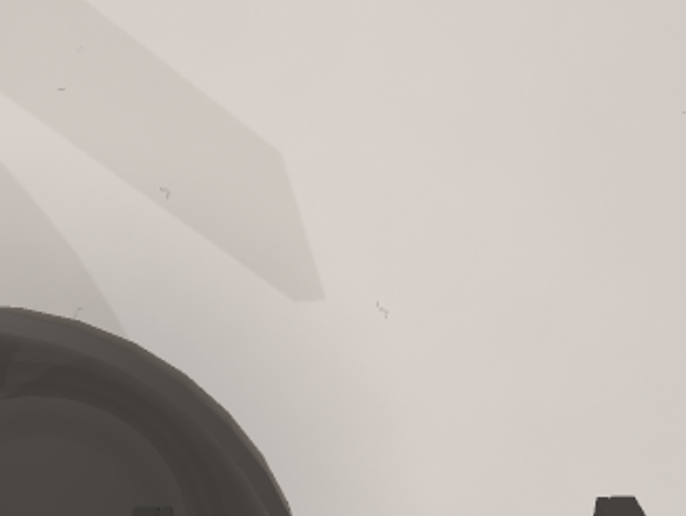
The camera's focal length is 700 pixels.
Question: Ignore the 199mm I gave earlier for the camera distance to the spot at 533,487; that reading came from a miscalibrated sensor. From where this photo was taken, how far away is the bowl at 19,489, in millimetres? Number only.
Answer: 150

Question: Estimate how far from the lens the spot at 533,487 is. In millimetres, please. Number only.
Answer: 163

